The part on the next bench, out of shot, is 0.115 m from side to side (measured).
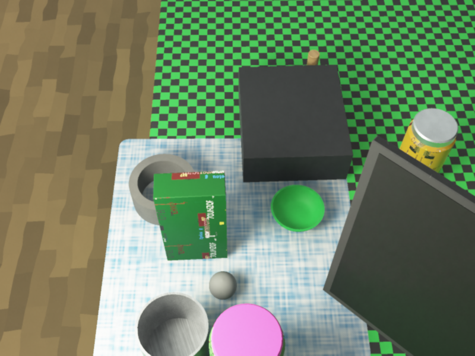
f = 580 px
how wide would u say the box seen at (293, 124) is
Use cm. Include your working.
Distance ≈ 91.8 cm
Edge pixels: (239, 124), (346, 121)
Apparent size = √((346 - 239)² + (124 - 121)²) = 107 px
Real size = distance × apparent size / focal length = 91.8 × 107 / 580 = 16.9 cm
